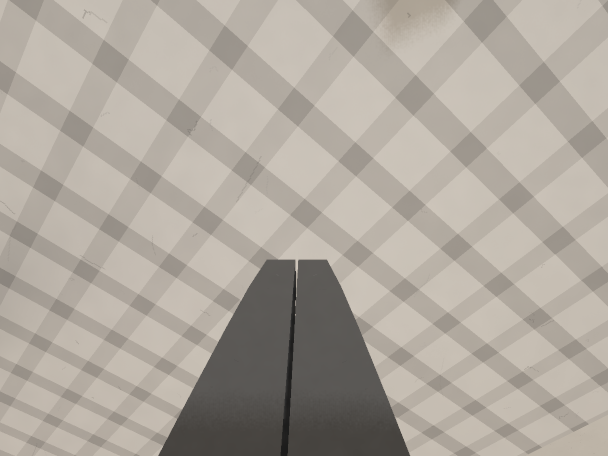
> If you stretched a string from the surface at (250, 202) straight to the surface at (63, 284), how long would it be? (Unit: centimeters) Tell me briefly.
Around 14.5 centimetres.
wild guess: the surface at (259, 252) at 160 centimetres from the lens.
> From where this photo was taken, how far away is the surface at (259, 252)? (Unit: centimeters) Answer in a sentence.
I'd estimate 20.6 centimetres.
